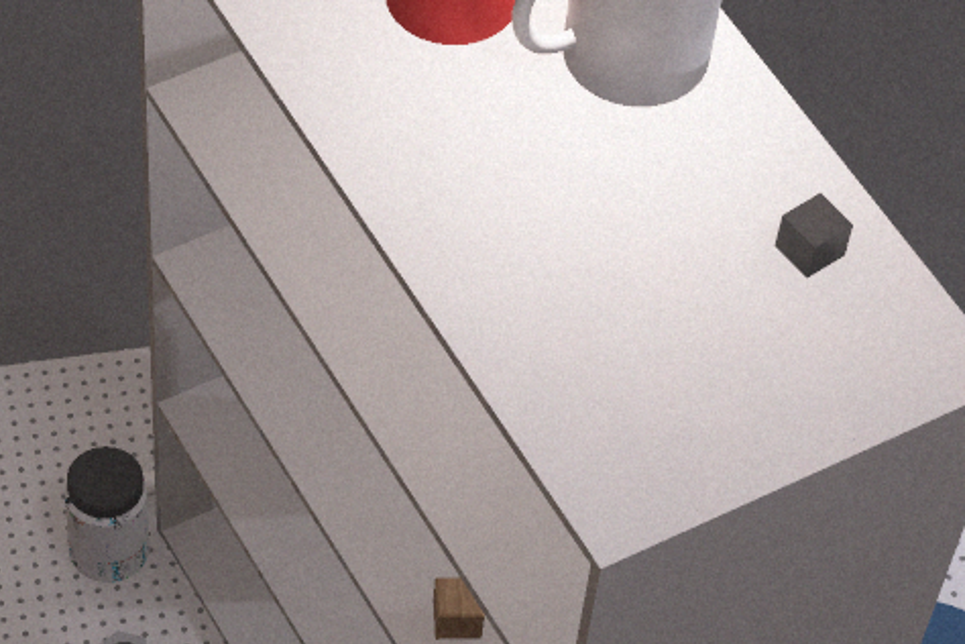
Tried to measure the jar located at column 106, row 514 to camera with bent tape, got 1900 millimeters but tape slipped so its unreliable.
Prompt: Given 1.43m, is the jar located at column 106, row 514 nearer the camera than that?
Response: no

